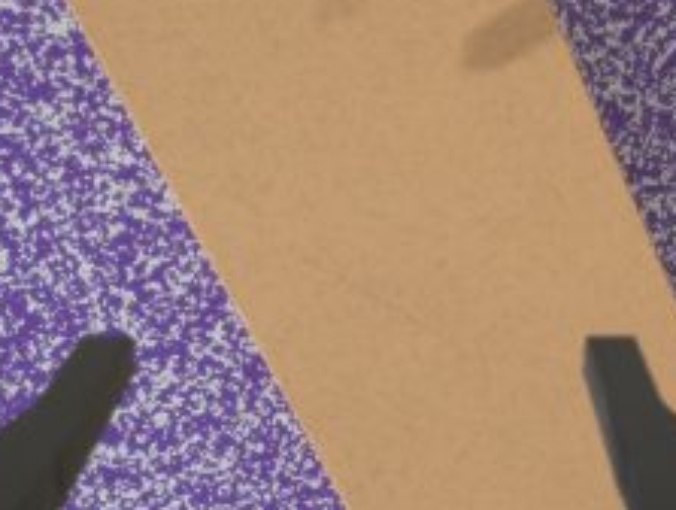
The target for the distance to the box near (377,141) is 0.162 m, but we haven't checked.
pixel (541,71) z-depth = 0.182 m
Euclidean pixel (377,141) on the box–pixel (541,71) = 0.038 m
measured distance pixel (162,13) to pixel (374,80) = 0.044 m
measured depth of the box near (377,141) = 0.183 m
